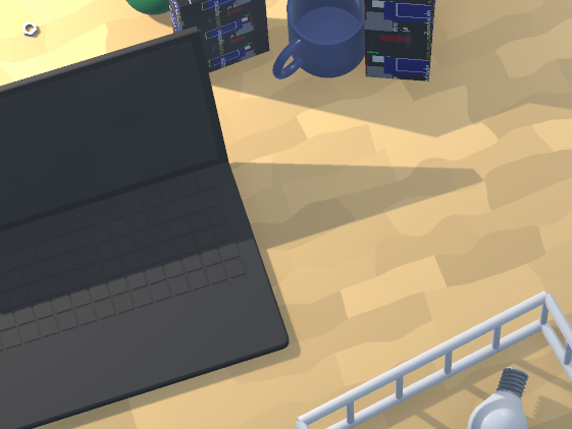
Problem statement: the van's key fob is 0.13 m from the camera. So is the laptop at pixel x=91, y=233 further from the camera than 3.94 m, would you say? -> No.
